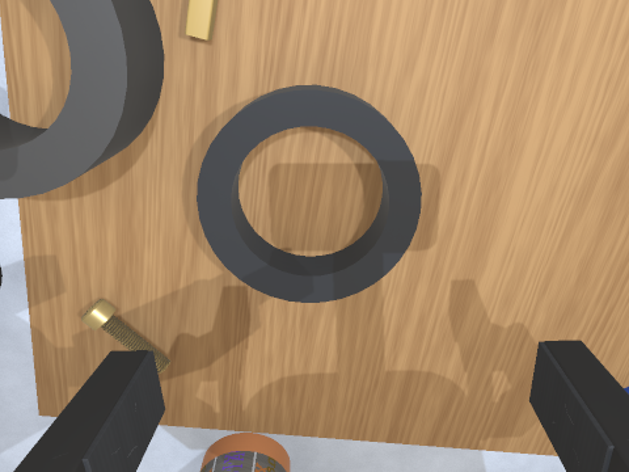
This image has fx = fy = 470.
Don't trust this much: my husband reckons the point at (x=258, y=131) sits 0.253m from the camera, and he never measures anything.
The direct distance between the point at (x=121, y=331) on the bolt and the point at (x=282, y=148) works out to 0.136m.
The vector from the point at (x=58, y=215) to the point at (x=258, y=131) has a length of 0.121m.
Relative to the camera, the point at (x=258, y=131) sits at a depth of 0.214m.
